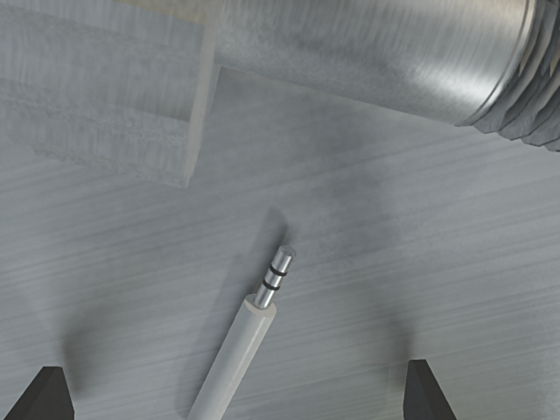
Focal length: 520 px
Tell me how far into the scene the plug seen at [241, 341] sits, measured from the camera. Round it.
4 in.
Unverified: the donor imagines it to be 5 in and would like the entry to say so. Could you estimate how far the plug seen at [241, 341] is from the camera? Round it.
4 in.
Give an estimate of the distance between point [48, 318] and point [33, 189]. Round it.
1 in.
